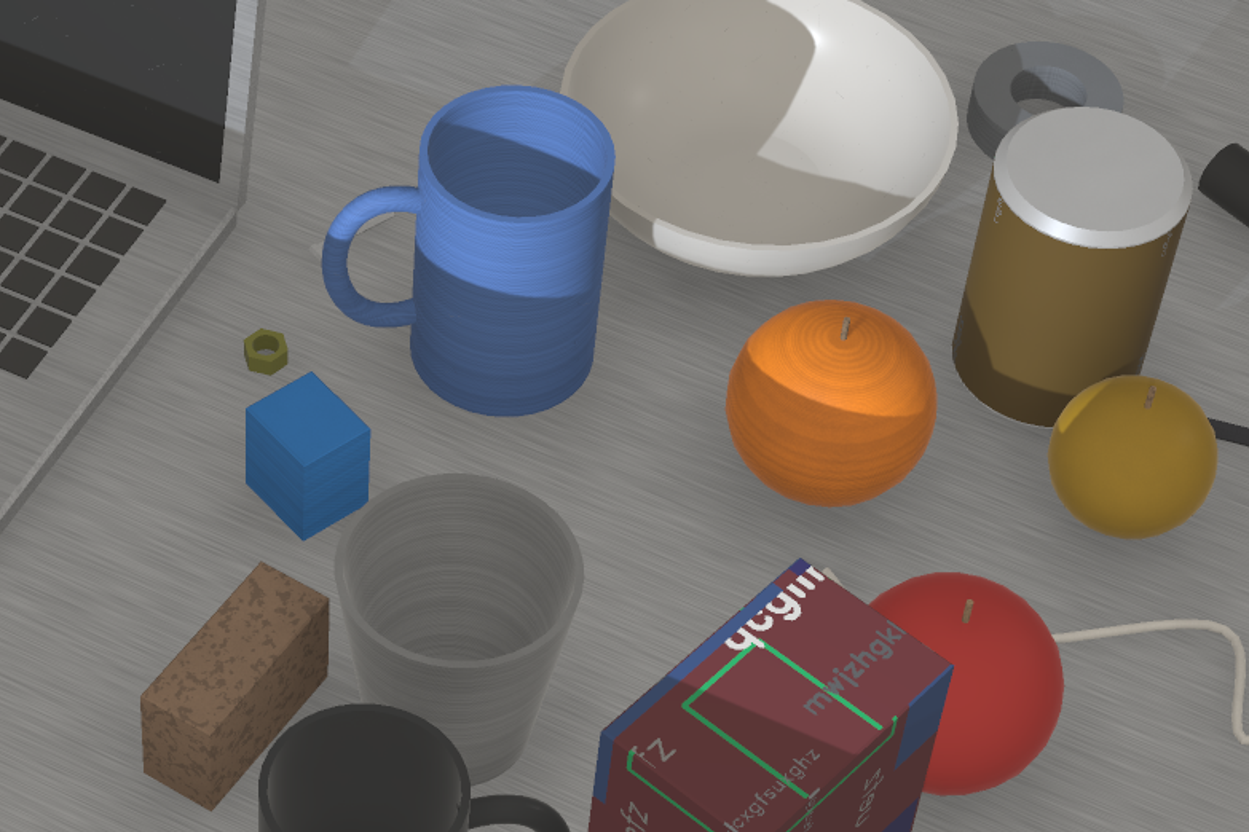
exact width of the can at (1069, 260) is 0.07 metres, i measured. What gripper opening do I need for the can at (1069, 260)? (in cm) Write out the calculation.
Actual size ≈ 7.0 cm (from the question)
No estimate is needed, so the answer is 7.0 cm.
